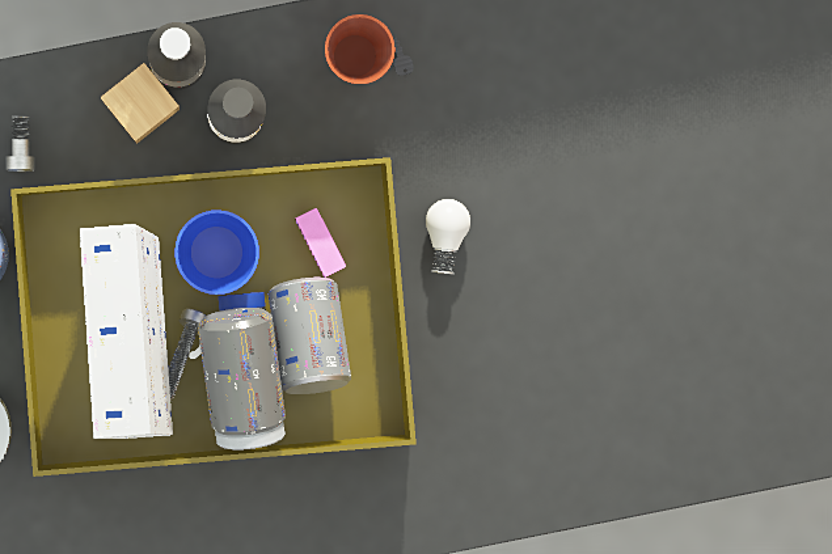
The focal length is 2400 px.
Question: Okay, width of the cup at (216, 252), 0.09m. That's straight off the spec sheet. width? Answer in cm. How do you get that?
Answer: True span ~ 9.0 cm (from the question)
Answer: 9.0 cm
